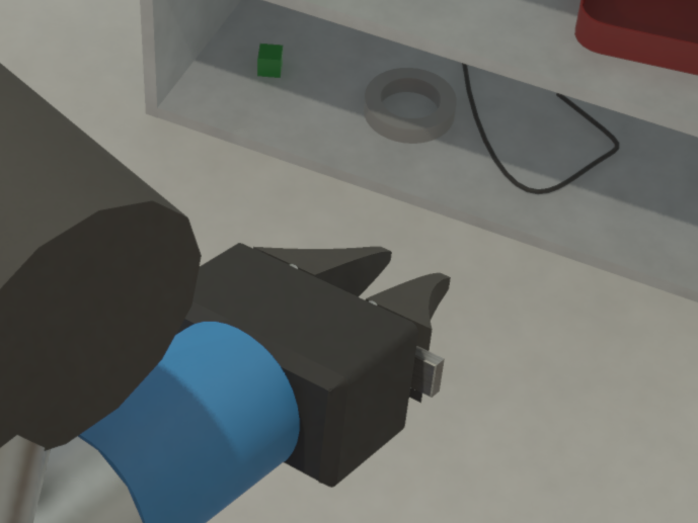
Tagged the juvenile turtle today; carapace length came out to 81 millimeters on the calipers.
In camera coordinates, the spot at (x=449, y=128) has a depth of 2010 millimeters.
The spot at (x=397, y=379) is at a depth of 535 millimeters.
